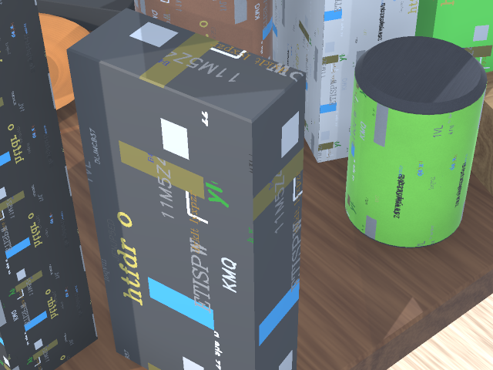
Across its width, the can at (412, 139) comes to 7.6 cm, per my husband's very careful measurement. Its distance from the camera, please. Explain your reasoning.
Physical span: about 7.6 cm (given)
Opposite edges: (349, 131), (474, 152)
Apparent span = sqrt((474 - 349)^2 + (152 - 131)^2) = 127 px
Focal length: about 950 px
Depth = focal length * physical span / apparent span = 950 * 7.6 / 127 = 56.9 cm
